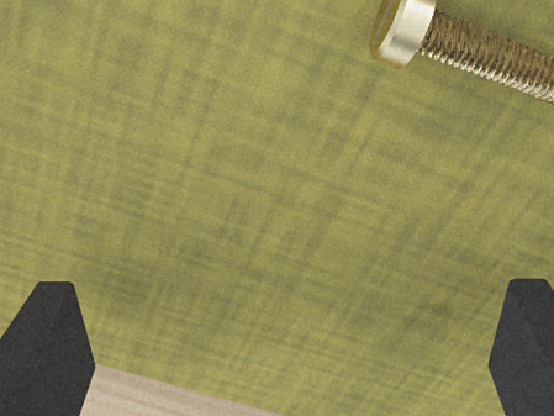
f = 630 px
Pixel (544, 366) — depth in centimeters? roughly 8.8 centimeters
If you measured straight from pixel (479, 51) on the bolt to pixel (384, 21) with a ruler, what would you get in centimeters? roughly 1.3 centimeters
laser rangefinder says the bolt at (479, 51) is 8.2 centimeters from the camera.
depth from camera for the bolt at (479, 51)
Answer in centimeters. 8.2 centimeters
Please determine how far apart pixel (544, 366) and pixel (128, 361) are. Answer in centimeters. roughly 8.1 centimeters
